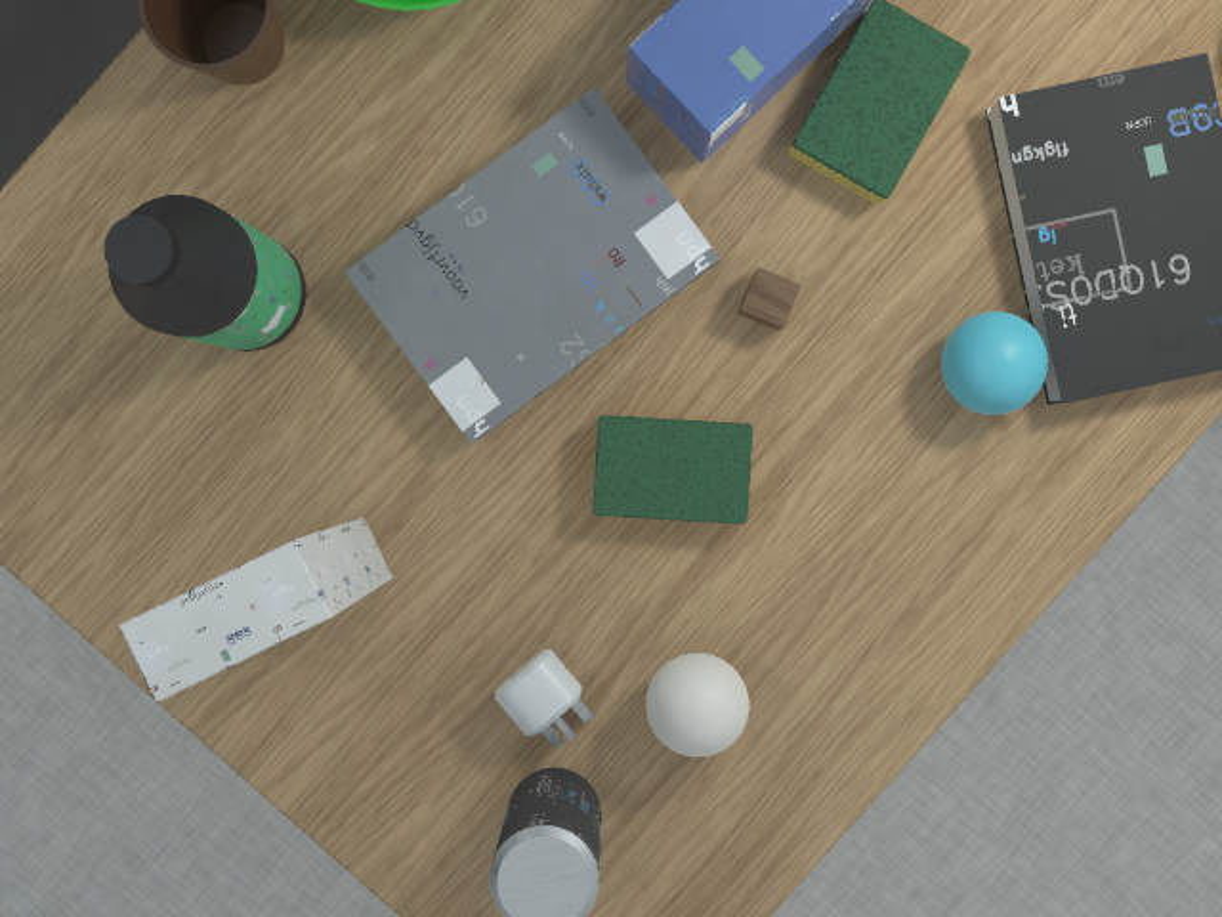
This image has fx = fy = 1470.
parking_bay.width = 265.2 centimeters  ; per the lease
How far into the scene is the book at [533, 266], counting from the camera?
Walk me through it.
Physical size ≈ 16.9 cm
Endpoints: (409, 357), (656, 174)
Size in pixels = √((656 − 409)² + (357 − 174)²) = 307 px
Depth = focal length × physical size ÷ size in pixels = 1470 × 16.9 ÷ 307 = 80.9 cm
